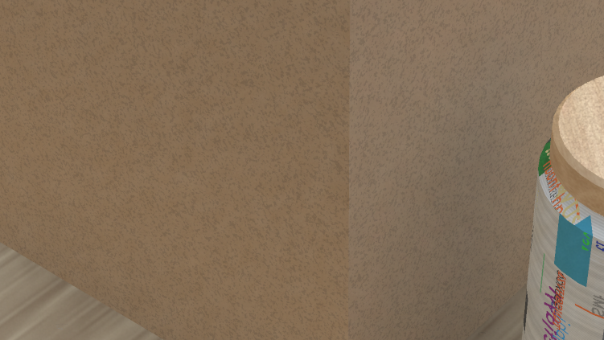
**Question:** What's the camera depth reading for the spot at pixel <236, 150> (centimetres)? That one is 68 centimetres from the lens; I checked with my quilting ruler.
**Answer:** 68 centimetres

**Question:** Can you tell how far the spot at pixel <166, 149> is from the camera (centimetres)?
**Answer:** Around 71.2 centimetres

